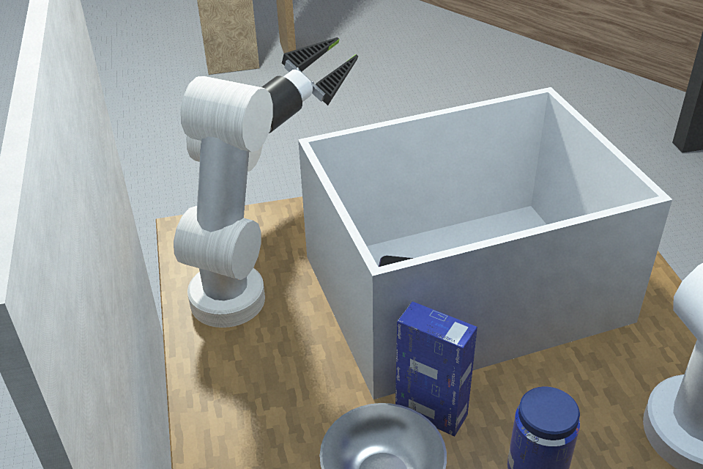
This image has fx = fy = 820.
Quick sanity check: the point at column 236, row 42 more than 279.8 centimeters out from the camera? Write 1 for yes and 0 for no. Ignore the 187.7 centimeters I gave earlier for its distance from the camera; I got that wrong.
1.
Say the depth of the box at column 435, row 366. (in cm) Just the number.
96
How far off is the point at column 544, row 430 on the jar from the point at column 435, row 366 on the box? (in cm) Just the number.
14.5
